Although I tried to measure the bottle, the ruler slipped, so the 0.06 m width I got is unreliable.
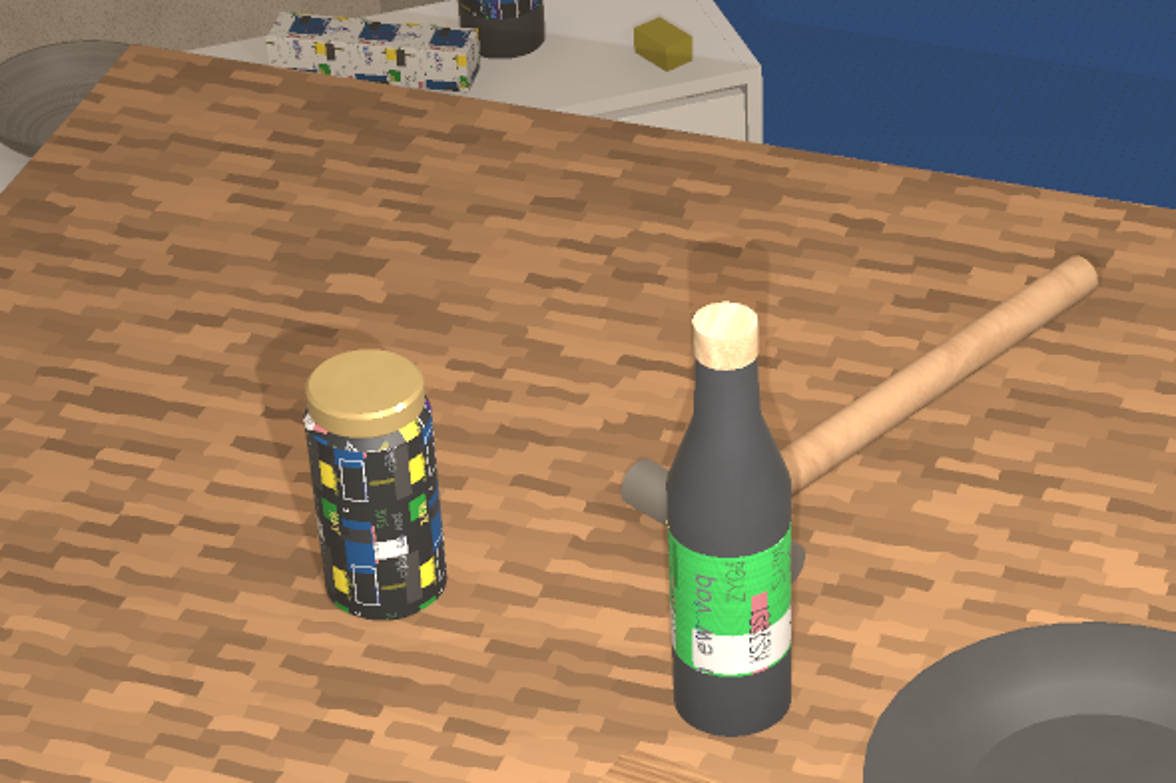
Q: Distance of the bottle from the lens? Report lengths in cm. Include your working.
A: True size ≈ 5.8 cm
Endpoints: (668, 520), (790, 520)
Size in pixels = 790 − 668 = 122 px
Focal length ≈ 3250 px
Distance from the camera = focal length × true size ÷ size in pixels = 3250 × 5.8 ÷ 122 = 154.5 cm
